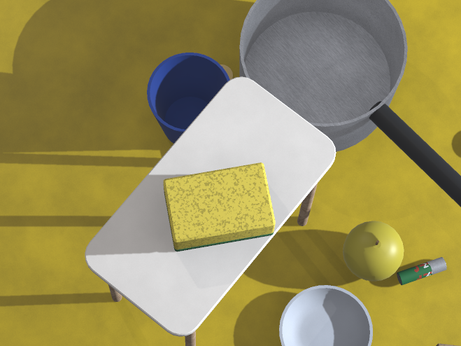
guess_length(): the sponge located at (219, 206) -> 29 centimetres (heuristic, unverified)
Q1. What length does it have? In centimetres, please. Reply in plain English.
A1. Maybe 9 centimetres.

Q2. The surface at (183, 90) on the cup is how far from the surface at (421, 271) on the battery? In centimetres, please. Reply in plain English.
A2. I'd say 31 centimetres.

